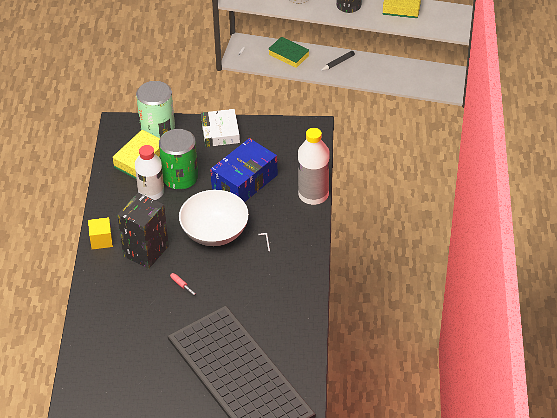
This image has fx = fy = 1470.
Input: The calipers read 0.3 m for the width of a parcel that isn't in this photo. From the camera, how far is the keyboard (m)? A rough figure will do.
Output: Looks like 2.7 m.
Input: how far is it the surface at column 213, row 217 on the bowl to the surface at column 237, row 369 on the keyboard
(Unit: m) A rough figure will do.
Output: About 0.4 m apart.
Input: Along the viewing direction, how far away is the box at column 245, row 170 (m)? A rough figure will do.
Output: About 3 m.
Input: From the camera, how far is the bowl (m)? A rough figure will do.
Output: Looks like 3 m.
